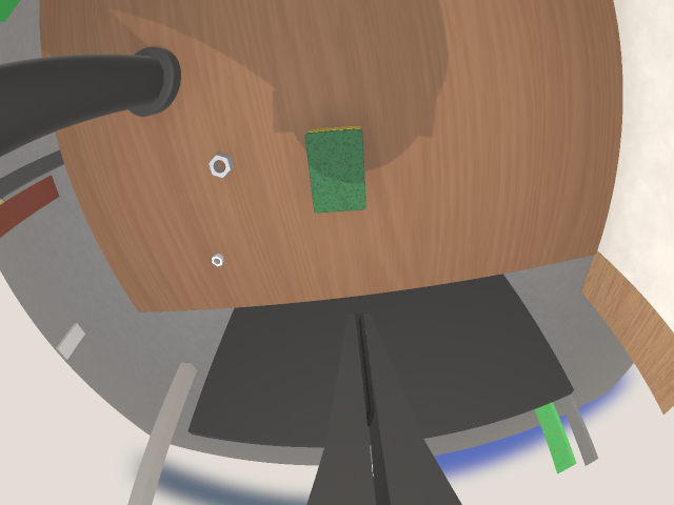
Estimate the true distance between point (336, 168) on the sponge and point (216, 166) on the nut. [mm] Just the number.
151
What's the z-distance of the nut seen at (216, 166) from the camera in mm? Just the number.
300
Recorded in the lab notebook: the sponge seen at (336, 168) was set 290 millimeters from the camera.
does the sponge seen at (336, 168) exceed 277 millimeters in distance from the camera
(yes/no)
yes
